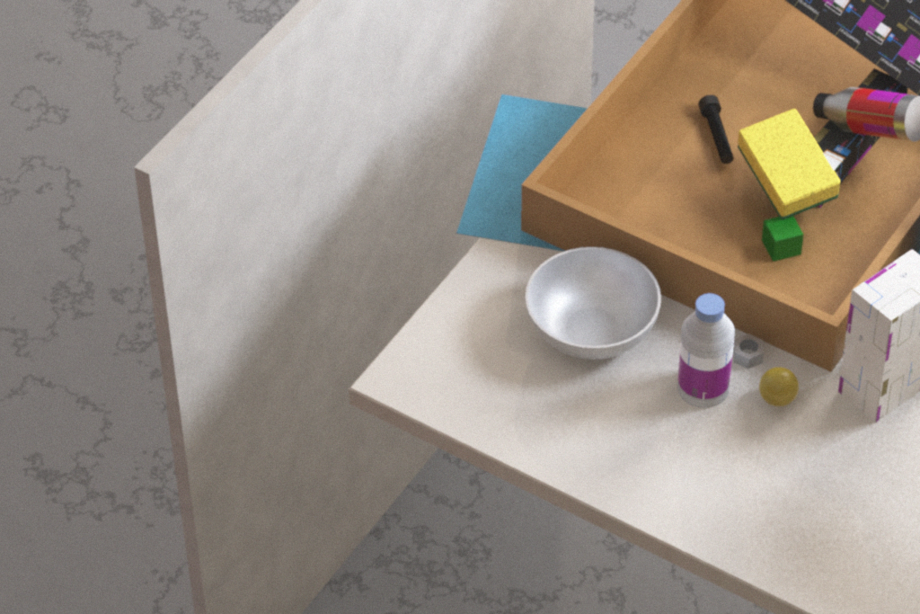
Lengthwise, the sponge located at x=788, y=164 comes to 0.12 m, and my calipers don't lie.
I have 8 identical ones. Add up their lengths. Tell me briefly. That comes to 0.96 m.
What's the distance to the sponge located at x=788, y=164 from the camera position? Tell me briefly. 3.28 m from the camera.
